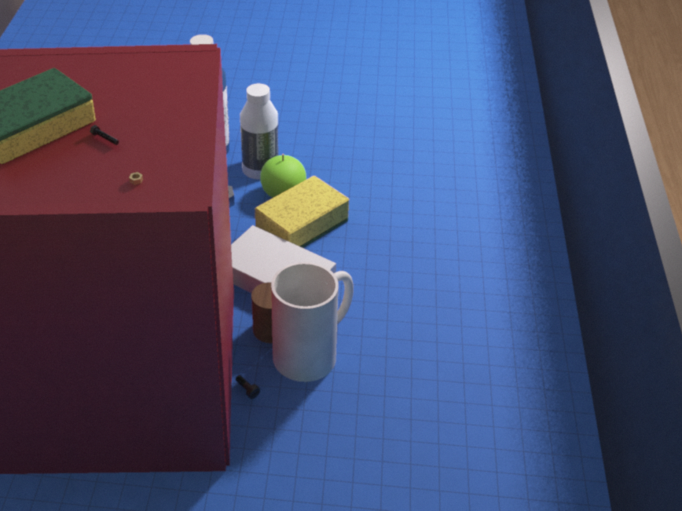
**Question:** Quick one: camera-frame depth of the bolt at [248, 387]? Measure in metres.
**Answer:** Roughly 1.07 meters.

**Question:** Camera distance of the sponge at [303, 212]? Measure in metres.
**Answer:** Roughly 1.254 meters.

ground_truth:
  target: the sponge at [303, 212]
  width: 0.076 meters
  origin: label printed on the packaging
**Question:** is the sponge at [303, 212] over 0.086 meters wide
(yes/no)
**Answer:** No.

